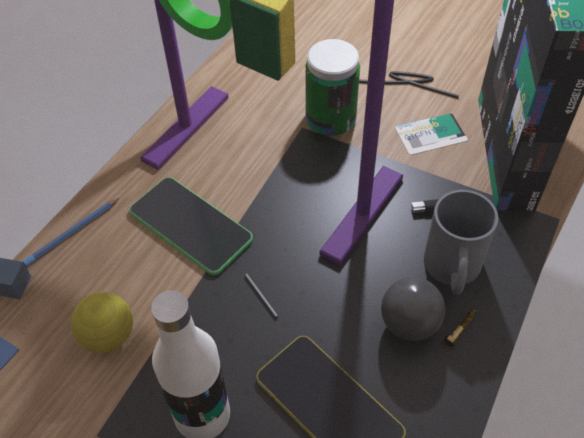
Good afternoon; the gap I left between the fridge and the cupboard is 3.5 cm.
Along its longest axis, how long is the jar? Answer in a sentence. I make the jar about 12.8 cm.
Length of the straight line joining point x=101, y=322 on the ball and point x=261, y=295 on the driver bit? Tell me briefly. Roughly 18.6 cm in a straight line.
